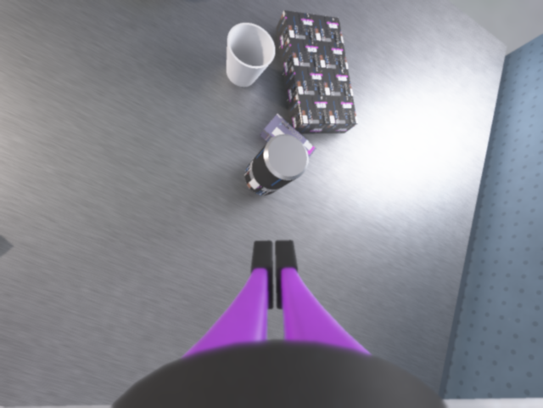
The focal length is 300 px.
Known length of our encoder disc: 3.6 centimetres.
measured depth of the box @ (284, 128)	52 centimetres
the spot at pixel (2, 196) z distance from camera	39.8 centimetres
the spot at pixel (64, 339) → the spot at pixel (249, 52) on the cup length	52.4 centimetres
